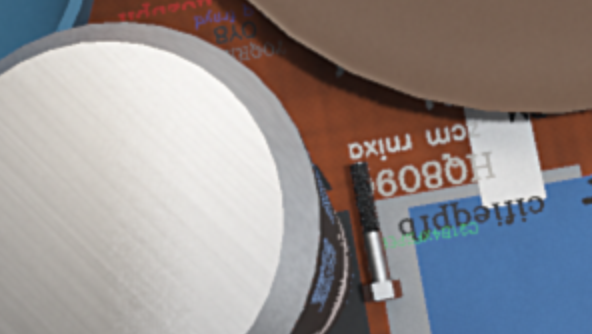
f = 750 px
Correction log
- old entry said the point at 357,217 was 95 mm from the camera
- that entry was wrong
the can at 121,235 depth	91 mm
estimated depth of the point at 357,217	223 mm
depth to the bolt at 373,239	213 mm
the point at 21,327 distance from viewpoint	90 mm
